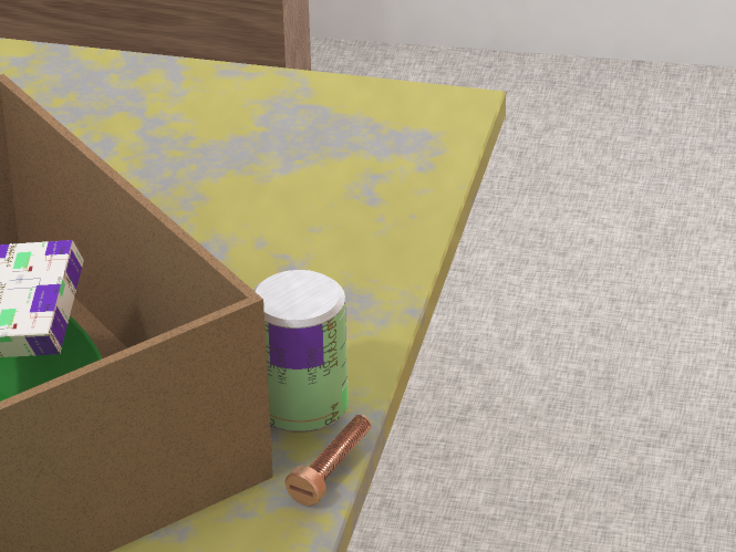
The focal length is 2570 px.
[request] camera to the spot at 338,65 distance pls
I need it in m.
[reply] 4.31 metres
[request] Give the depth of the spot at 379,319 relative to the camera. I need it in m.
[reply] 2.15 metres
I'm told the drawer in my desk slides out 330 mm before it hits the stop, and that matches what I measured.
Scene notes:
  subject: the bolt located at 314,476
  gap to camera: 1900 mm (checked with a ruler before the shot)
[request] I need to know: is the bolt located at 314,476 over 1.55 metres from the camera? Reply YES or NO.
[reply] YES
